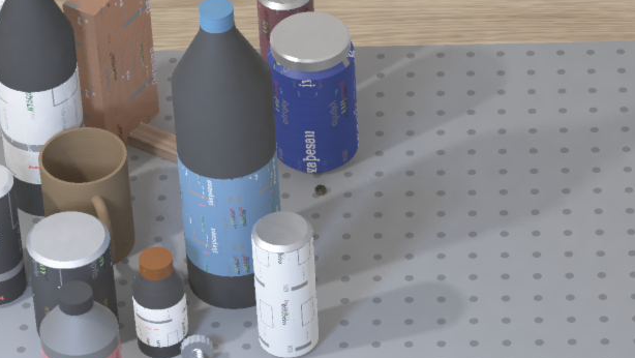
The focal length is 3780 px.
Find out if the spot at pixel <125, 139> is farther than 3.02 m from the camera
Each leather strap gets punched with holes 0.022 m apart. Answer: Yes.
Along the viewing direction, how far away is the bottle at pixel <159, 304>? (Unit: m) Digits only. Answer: 3.31
